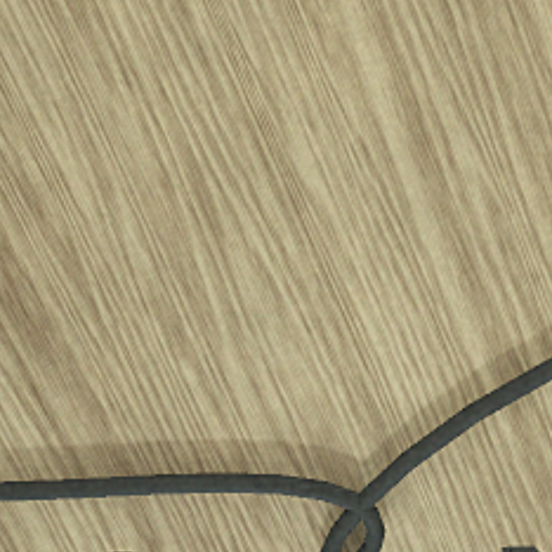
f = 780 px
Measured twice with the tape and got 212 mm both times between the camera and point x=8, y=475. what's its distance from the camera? 212 mm
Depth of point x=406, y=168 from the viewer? 181 mm
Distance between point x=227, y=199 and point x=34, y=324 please 58 mm
